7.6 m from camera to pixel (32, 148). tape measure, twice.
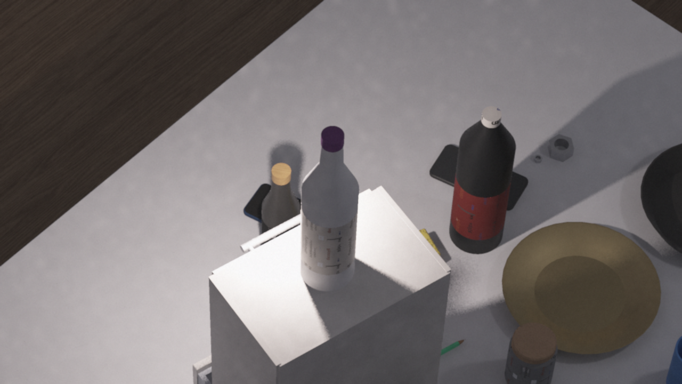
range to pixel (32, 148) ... 7.6 m
